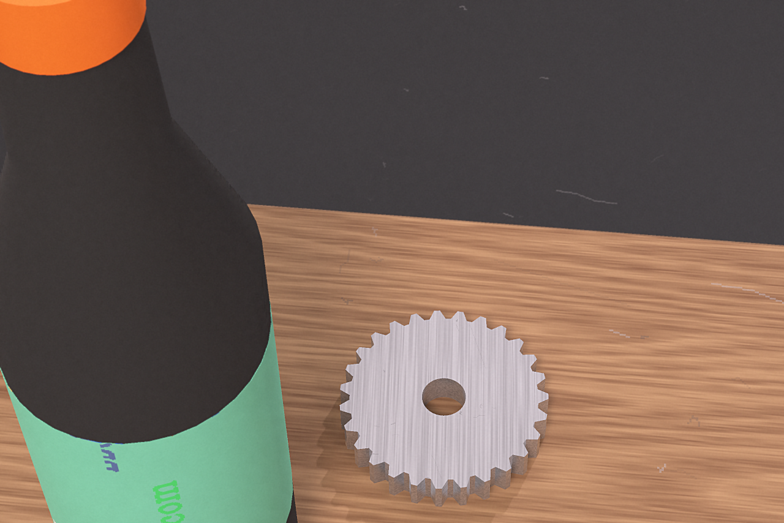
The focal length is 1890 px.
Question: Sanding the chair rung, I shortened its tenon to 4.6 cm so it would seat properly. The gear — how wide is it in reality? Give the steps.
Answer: Distance ≈ 52.4 cm
Endpoints: (340, 408), (547, 408)
Size in the image = 547 - 340 = 207 px
Physical size = distance * size in the image / focal length = 52.4 * 207 / 1890 = 5.7 cm
